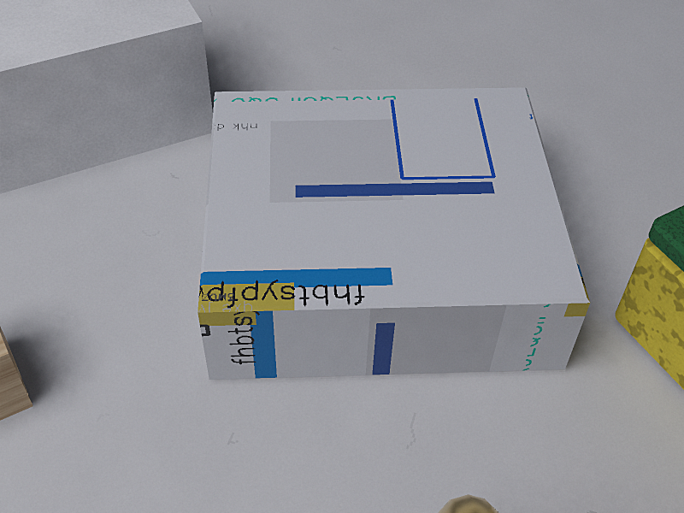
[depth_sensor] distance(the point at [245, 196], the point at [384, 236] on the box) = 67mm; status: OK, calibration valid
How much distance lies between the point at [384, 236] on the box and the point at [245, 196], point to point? Based on your figure, 67mm.
